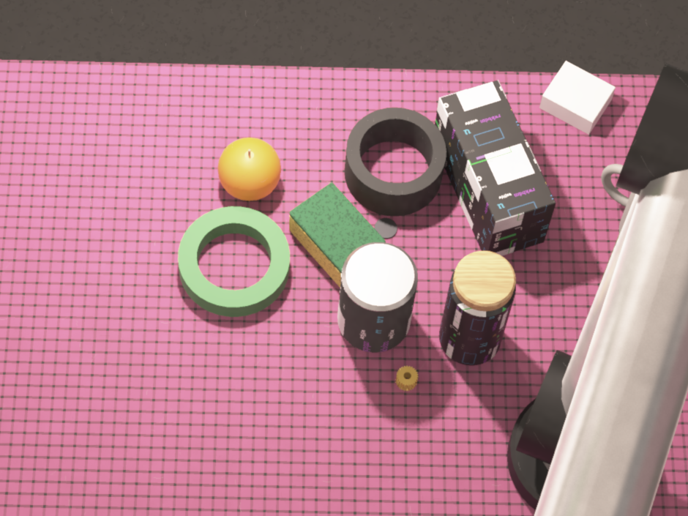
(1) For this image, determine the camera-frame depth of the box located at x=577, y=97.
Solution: 2.04 metres
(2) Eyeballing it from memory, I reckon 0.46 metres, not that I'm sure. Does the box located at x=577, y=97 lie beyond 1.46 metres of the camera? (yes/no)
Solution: yes
